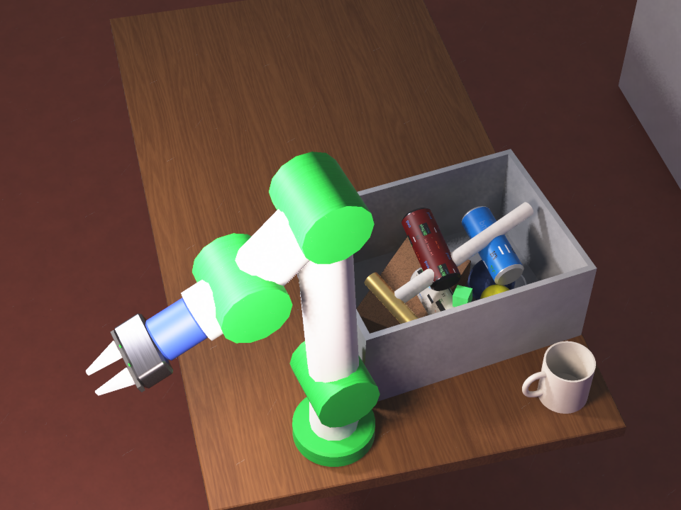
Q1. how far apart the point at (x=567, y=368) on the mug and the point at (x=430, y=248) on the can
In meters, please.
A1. 0.3 metres.

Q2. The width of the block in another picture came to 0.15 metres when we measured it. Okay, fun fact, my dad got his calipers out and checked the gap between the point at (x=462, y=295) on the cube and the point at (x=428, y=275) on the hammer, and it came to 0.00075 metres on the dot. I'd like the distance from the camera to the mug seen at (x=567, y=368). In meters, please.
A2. 2.11 metres.

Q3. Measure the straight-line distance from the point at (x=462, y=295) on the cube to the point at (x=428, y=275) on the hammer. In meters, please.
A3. Roughly 0.06 metres. The 0.00075 metres figure must have the wrong number or unit.

